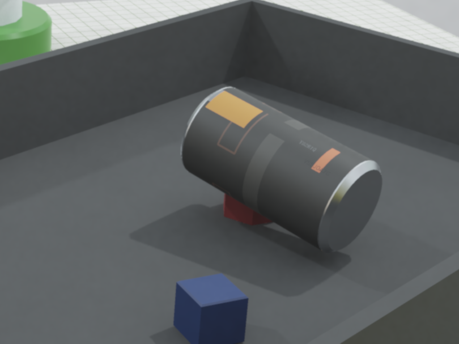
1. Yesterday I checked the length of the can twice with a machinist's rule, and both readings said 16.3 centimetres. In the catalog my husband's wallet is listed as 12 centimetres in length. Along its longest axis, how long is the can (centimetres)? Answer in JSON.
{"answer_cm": 16.3}
